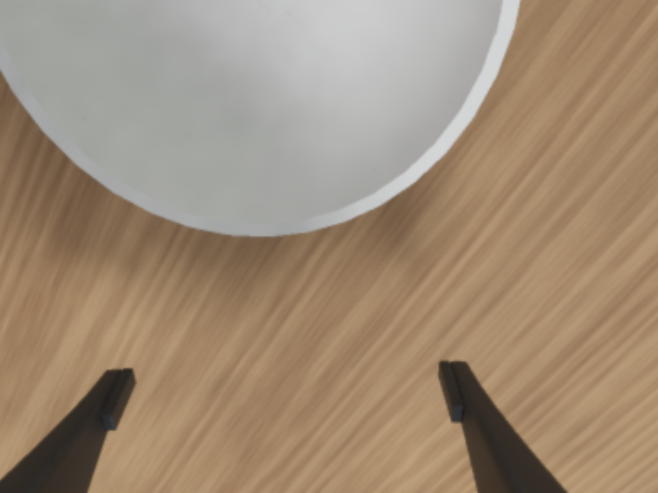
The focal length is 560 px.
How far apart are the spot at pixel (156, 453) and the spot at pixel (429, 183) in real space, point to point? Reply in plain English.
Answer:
Roughly 131 mm.
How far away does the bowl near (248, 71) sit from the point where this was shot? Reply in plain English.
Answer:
About 130 mm.
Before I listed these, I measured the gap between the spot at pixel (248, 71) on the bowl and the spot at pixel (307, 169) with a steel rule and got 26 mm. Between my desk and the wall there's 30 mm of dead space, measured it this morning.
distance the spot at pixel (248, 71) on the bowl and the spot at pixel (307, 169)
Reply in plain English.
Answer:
It's 26 mm.
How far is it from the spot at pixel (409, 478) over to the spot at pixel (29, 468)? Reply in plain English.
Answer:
Straight line: 139 mm.
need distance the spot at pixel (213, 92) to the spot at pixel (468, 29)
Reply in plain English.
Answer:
57 mm
